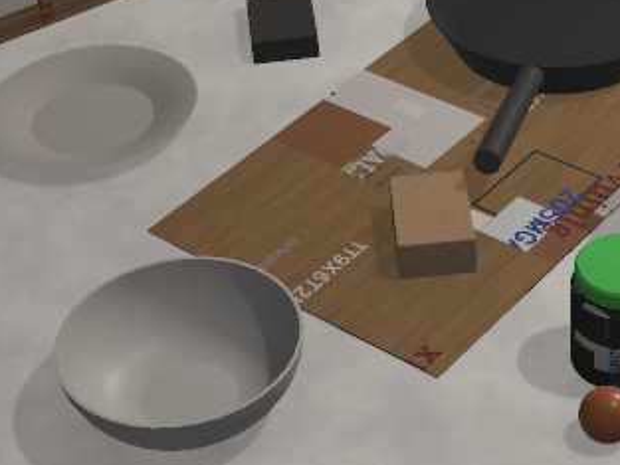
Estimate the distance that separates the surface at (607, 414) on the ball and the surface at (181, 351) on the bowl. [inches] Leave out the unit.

12.8

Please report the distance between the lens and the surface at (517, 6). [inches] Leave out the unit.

64.3

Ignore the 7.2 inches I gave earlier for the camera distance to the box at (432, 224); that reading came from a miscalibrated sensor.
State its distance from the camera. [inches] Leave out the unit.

53.1

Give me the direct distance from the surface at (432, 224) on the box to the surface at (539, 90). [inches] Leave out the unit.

9.3

